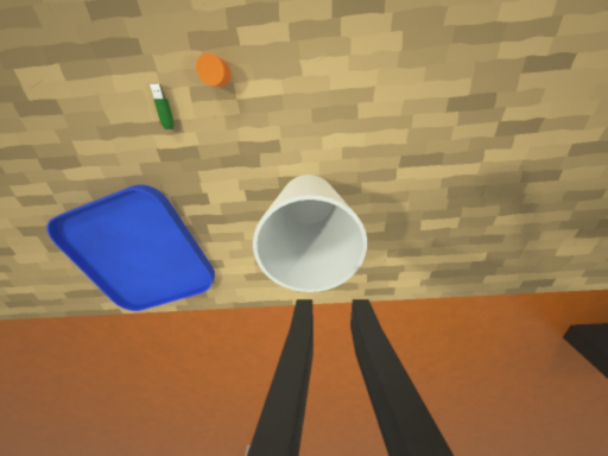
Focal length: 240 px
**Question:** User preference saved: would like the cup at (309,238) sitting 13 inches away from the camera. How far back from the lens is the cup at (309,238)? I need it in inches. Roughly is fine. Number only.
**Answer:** 10

